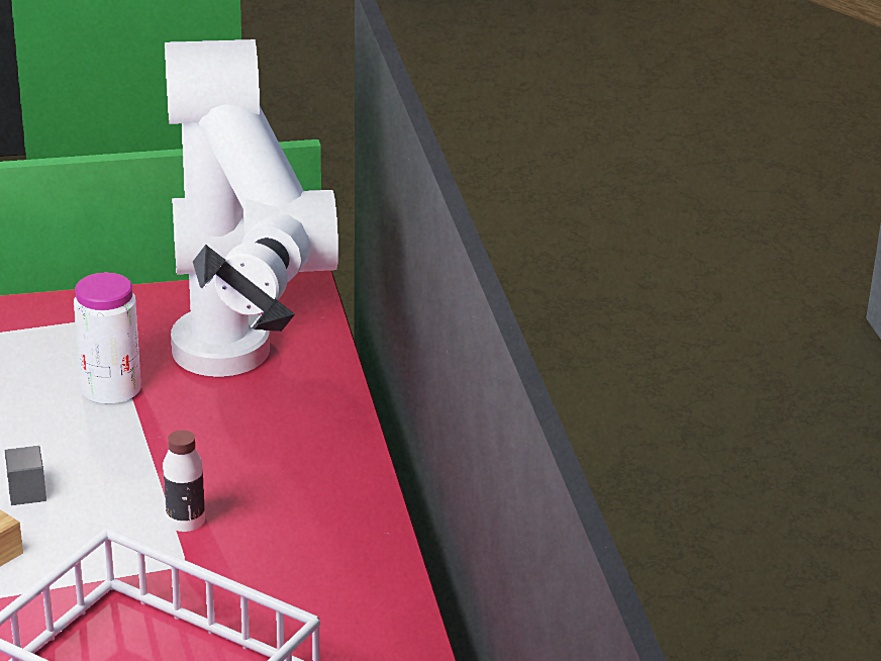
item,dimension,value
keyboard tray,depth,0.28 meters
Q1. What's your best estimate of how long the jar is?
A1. Around 0.16 meters

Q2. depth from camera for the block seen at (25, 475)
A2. Around 2.46 meters

